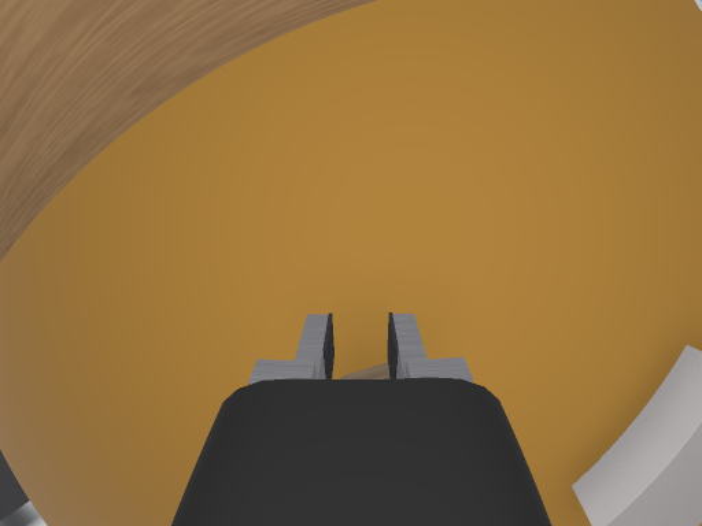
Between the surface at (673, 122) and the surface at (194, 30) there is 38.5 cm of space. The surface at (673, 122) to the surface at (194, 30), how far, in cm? 38.5
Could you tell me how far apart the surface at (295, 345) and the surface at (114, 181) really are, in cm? 16
